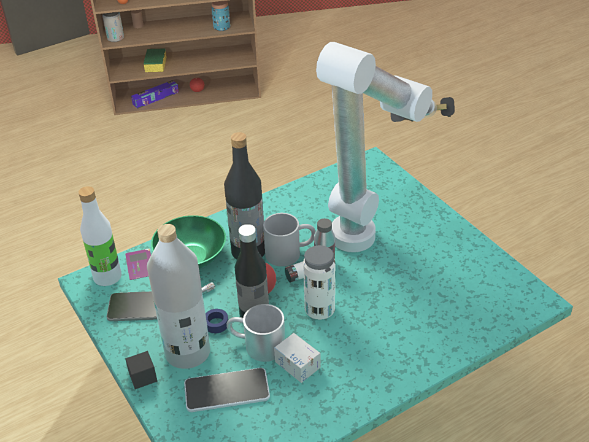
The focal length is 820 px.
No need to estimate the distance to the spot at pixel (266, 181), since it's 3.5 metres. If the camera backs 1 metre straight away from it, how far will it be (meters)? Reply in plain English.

Going by the figure you gave, it's 4.5 metres.

